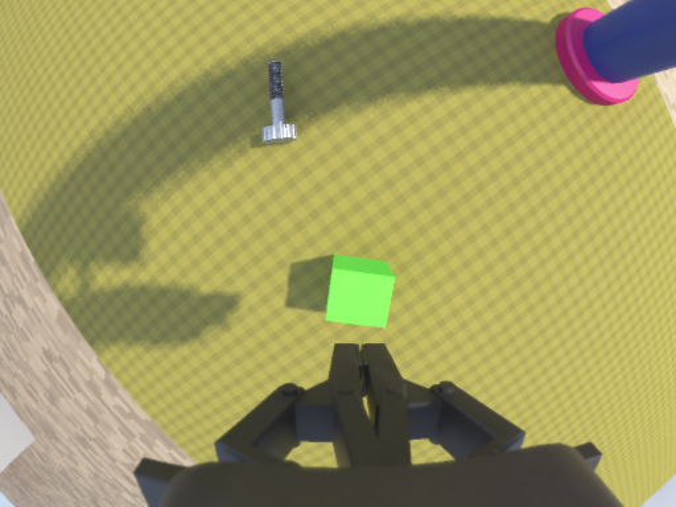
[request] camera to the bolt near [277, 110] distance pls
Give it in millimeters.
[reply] 213 mm
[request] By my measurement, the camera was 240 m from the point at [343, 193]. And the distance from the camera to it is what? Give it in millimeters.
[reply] I think there's been a mix-up: it looks like 239 mm, not 240 m.
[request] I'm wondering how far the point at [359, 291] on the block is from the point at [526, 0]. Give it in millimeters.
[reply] 279 mm
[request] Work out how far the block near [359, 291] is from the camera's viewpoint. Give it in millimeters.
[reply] 205 mm
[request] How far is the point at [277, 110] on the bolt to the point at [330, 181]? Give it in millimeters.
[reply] 62 mm
